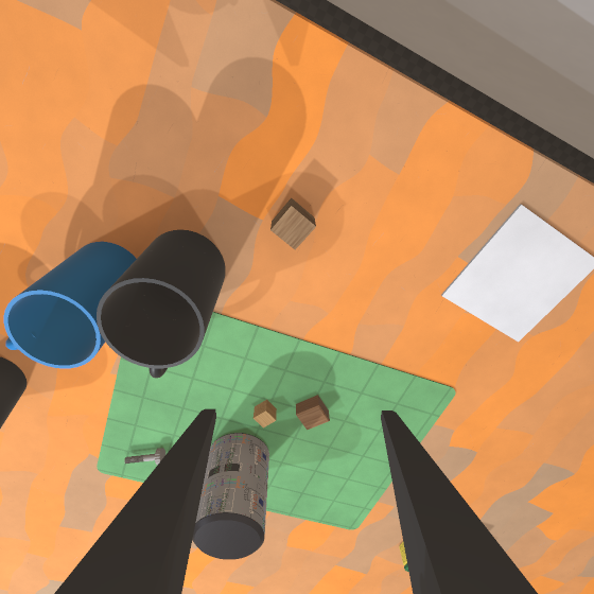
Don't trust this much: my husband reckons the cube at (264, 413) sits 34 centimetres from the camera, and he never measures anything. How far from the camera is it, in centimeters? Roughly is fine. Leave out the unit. 44
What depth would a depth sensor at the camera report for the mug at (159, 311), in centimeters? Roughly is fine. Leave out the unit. 36
